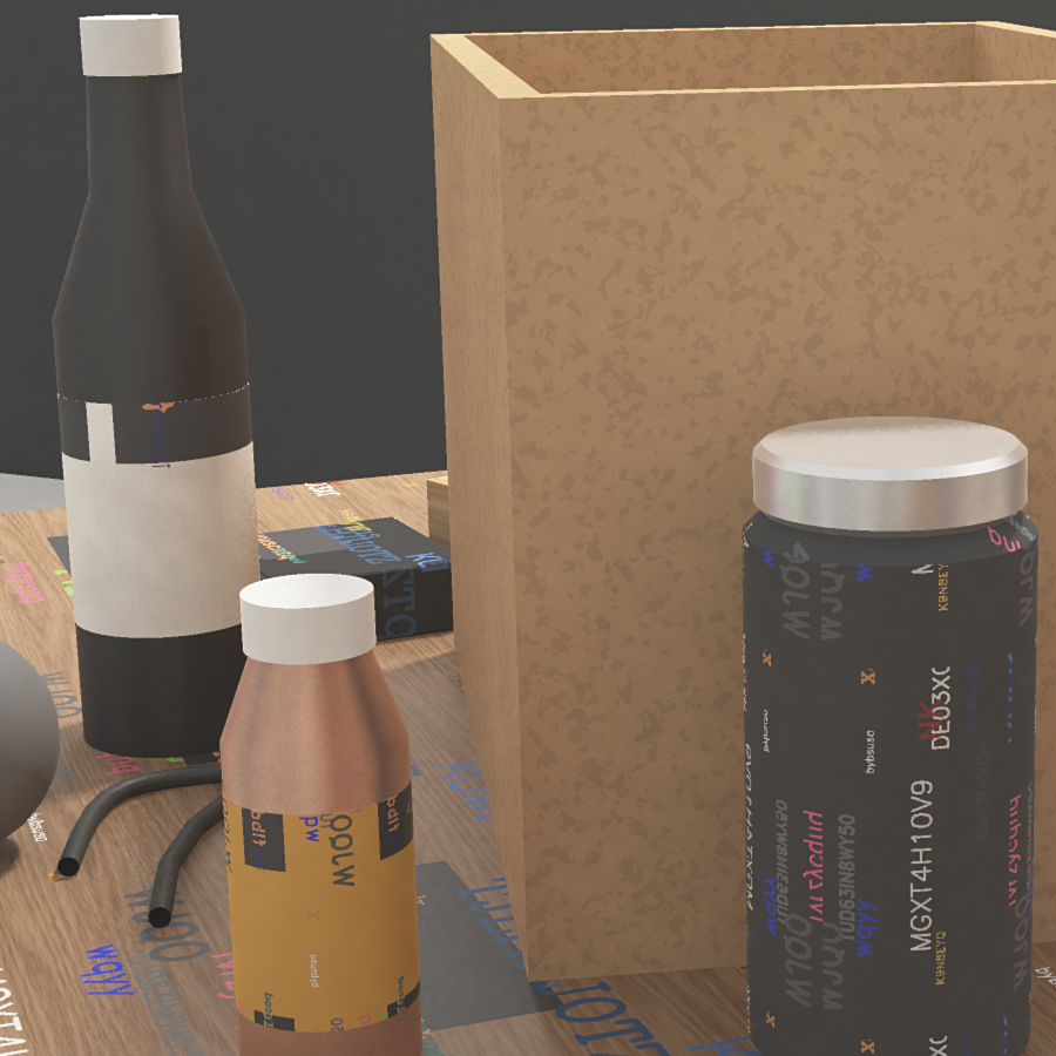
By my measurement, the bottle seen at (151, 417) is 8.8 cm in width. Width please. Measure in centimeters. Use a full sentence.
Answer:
Edge to edge, the bottle seen at (151, 417) spans 8.8 centimeters.
